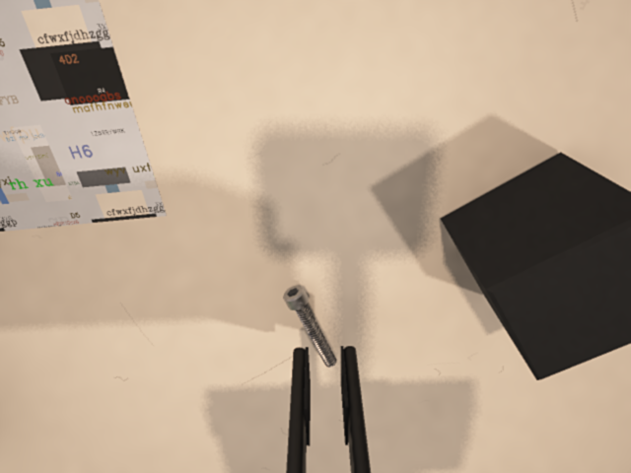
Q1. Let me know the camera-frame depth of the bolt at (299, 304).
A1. 158 millimeters.

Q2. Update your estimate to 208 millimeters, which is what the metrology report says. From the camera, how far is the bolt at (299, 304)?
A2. 208 millimeters.

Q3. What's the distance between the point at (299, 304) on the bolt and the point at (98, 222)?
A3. 107 millimeters.

